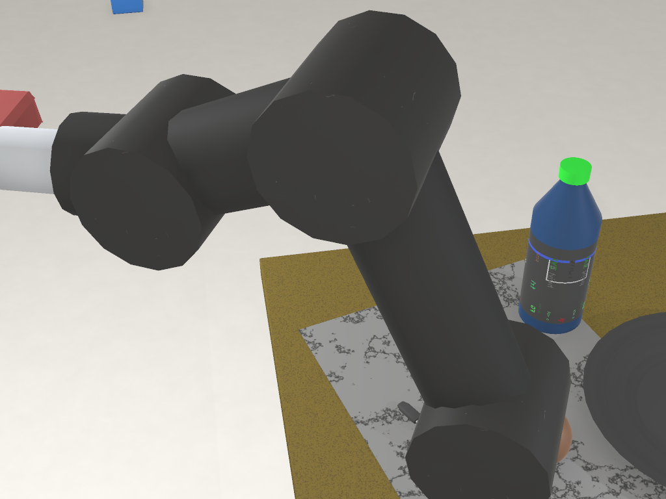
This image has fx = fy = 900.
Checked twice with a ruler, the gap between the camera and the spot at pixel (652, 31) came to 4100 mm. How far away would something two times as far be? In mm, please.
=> 8200 mm
